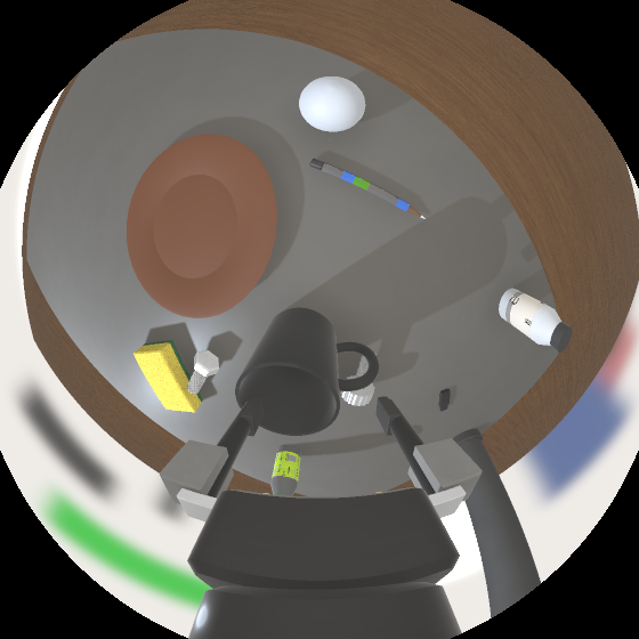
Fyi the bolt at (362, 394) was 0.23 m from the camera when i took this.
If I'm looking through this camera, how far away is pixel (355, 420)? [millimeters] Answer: It's 297 mm away.
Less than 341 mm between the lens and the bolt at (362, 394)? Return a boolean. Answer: true
